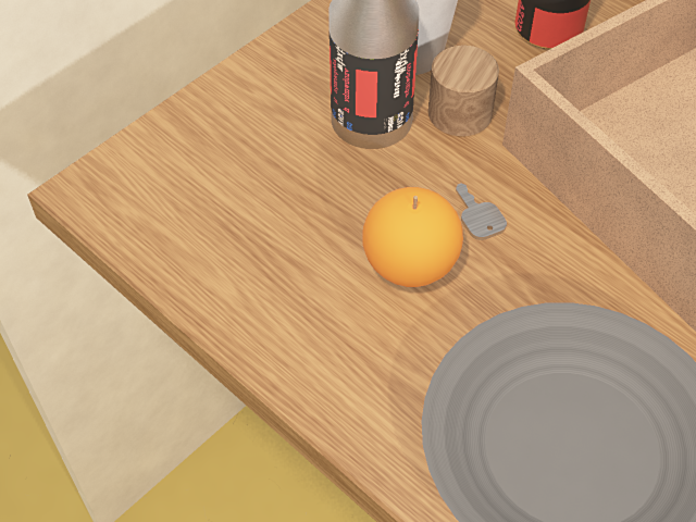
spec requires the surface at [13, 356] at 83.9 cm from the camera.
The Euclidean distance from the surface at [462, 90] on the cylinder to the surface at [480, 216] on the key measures 8.8 cm.
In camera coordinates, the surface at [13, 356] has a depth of 112.9 cm.
